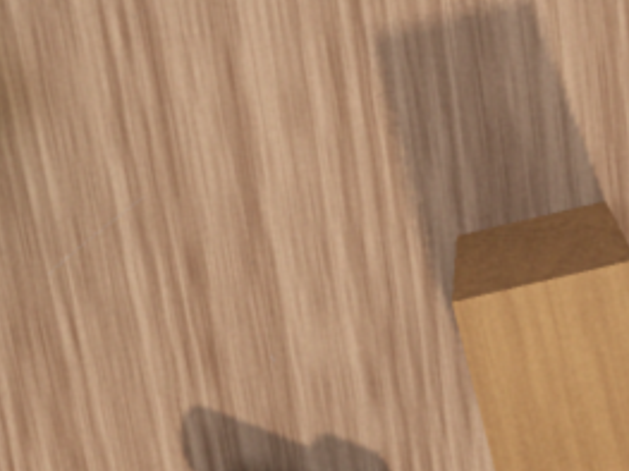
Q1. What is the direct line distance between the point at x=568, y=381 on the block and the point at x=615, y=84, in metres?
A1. 0.077 m

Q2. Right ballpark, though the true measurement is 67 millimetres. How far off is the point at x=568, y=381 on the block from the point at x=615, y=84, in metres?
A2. 0.067 m

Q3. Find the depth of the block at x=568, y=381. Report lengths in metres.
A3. 0.188 m

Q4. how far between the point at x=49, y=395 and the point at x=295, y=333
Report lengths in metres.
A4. 0.056 m

